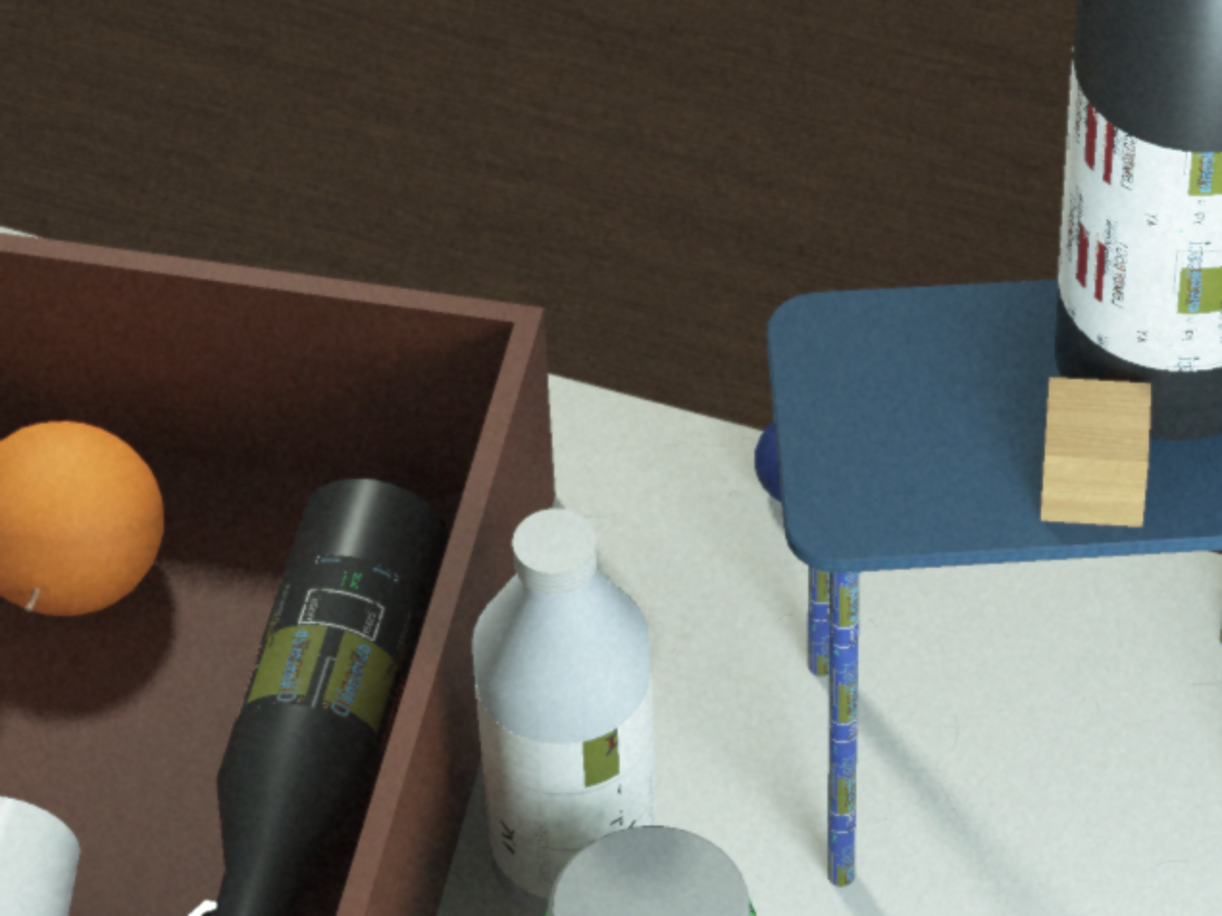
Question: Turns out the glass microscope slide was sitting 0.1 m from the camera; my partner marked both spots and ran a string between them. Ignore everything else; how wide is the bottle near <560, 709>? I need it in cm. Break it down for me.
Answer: Depth ≈ 170.8 cm
Opposite edges: (479, 718), (650, 706)
Apparent span = sqrt((650 - 479)^2 + (718 - 706)^2) = 171 px
Focal length ≈ 4550 px
Real span = depth * apparent span / focal length = 170.8 * 171 / 4550 = 6.4 cm
